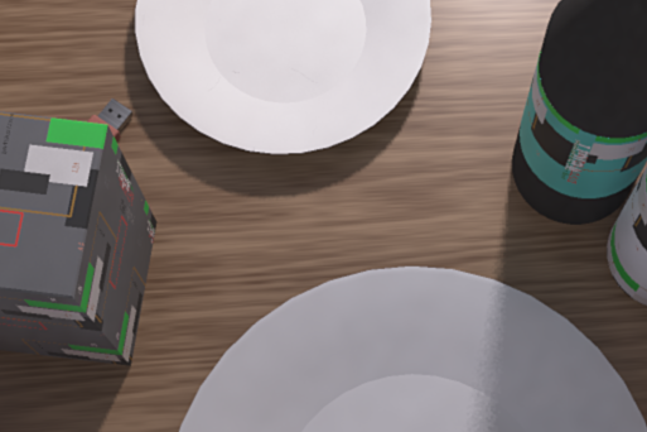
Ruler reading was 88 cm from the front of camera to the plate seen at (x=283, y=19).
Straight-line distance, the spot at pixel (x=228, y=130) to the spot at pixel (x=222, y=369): 14.7 cm.
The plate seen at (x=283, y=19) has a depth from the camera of 88 cm.
